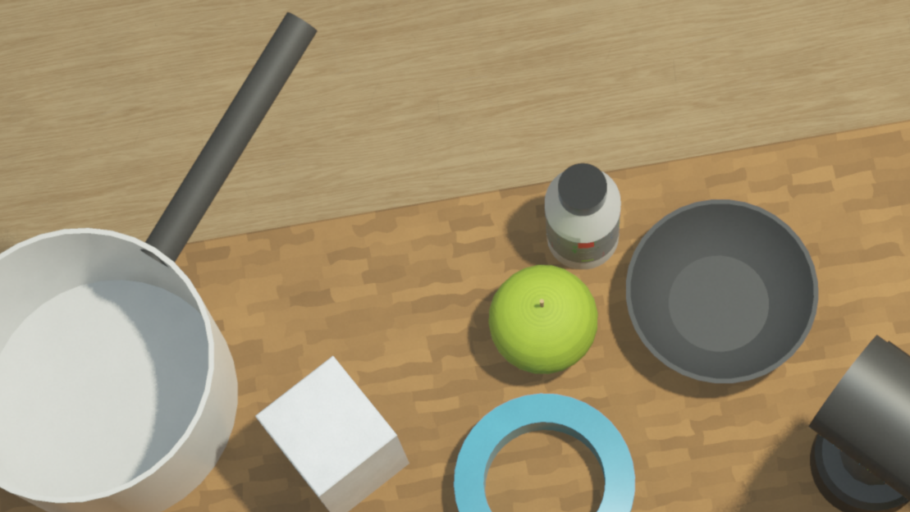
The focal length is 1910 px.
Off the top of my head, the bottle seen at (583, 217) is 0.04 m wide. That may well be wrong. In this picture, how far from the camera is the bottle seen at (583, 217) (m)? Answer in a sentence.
The camera is 1.17 m from the bottle seen at (583, 217).
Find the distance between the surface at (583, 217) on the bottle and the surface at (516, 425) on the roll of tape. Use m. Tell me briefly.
Approximately 0.14 m.
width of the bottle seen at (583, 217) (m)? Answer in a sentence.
It measures about 0.05 m.
